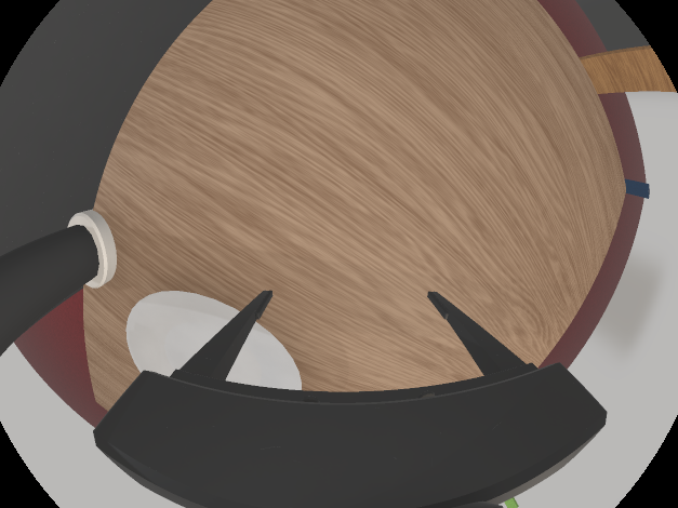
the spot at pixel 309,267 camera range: 20.9 cm
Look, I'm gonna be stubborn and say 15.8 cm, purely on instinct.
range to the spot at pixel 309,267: 20.9 cm
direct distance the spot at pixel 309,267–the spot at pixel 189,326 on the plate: 15 cm
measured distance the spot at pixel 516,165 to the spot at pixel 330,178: 21.6 cm
